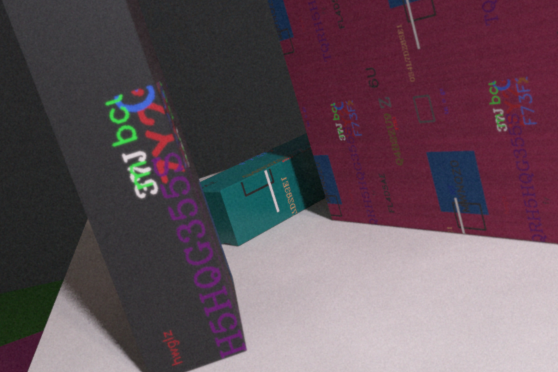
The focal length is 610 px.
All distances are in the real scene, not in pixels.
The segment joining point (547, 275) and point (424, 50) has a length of 11 centimeters.
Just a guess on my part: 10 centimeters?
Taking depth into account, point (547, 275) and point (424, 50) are 11 centimeters apart.
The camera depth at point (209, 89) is 345 centimeters.
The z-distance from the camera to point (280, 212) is 39 centimeters.
